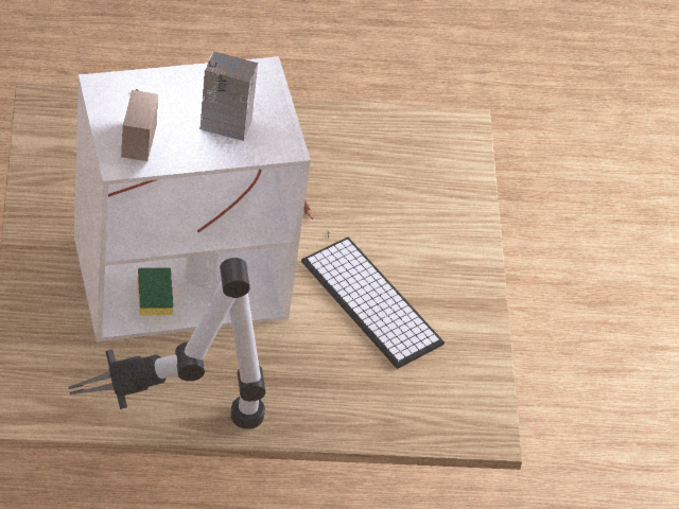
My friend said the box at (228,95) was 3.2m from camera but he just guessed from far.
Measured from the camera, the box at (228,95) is 4.63m away.
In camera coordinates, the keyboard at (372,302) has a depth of 5.12m.
